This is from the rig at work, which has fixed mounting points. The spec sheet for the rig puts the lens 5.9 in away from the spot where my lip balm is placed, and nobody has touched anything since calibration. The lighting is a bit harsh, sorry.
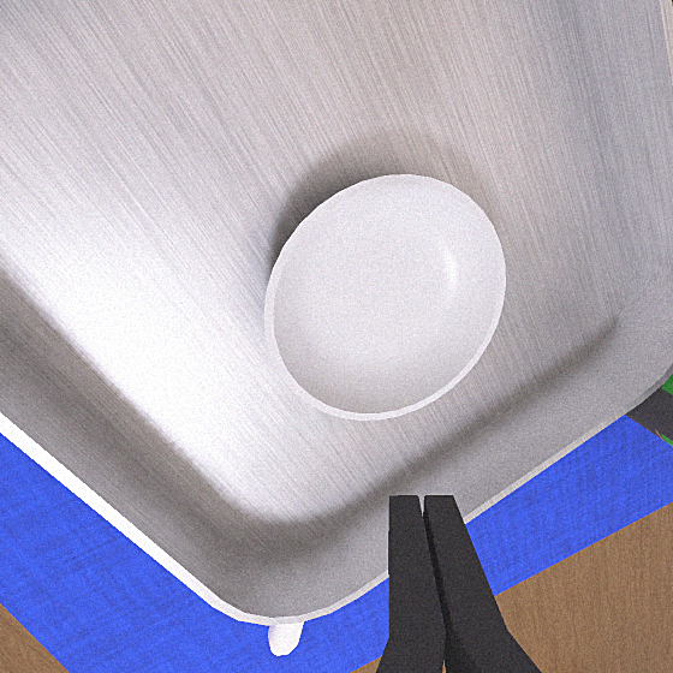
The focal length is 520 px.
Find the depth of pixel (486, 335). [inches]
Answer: roughly 7.7 in
